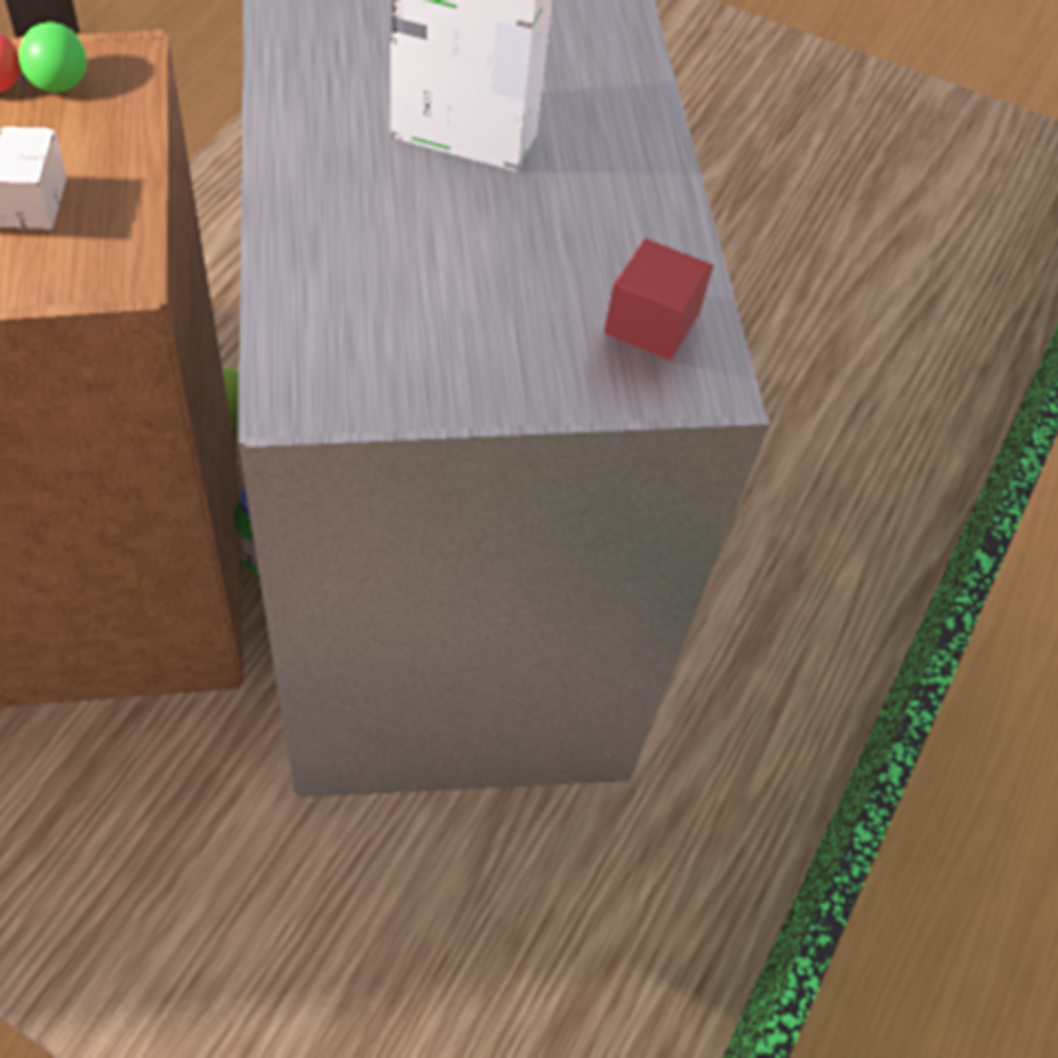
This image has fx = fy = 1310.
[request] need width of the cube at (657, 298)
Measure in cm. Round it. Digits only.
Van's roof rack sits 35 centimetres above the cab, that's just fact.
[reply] 5
